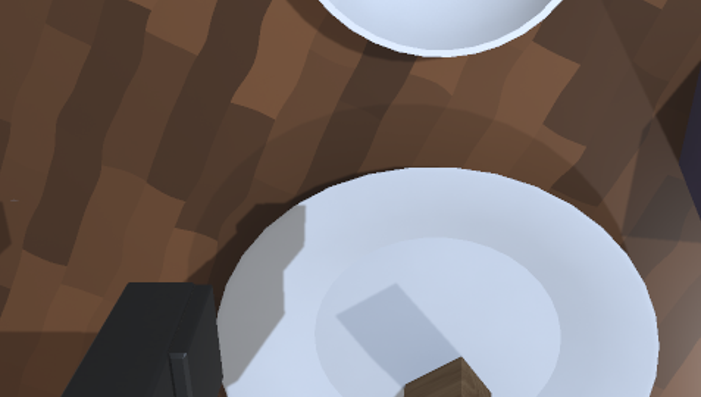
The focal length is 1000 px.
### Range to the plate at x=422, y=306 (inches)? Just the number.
19.7

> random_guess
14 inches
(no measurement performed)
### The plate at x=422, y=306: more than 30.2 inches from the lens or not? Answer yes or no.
No

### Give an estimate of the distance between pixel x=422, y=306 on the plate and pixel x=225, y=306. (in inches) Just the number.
3.8

